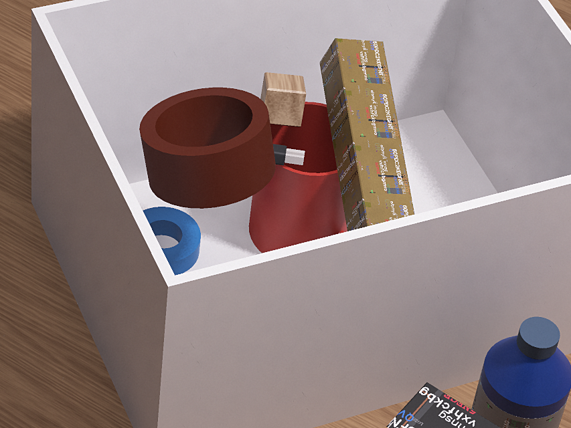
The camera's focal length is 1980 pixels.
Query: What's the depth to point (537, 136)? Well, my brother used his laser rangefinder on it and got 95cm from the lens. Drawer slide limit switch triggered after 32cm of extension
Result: 95cm
